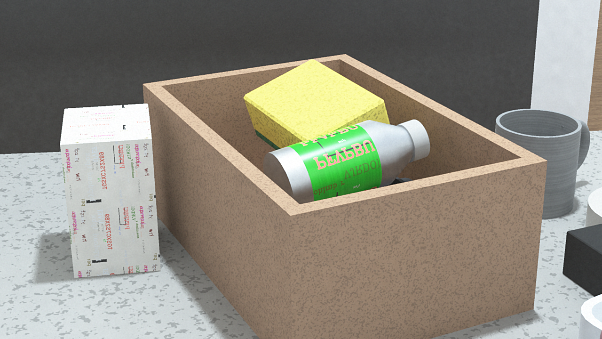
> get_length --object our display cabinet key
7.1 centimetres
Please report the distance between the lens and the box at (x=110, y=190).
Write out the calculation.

Physical size ≈ 13.8 cm
Edges: (102, 106), (117, 274)
Size in pixels = √((117 - 102)² + (274 - 106)²) = 169 px
Focal length ≈ 1020 px
Depth = focal length × physical size / size in pixels = 1020 × 13.8 / 169 = 83.3 cm
